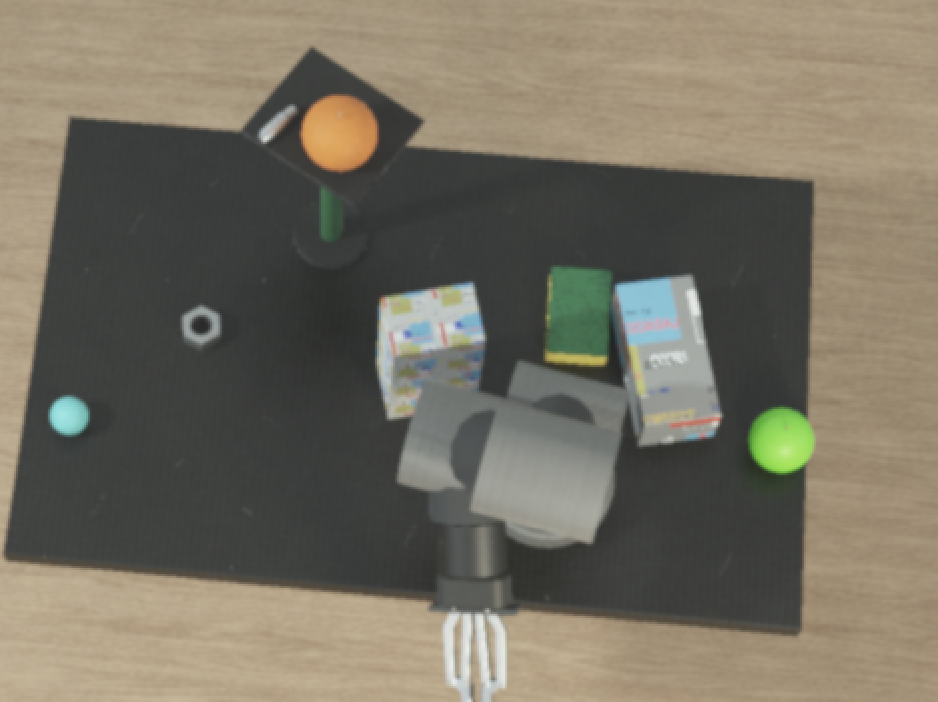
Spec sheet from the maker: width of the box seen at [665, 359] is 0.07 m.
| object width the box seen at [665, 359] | 0.07 m |
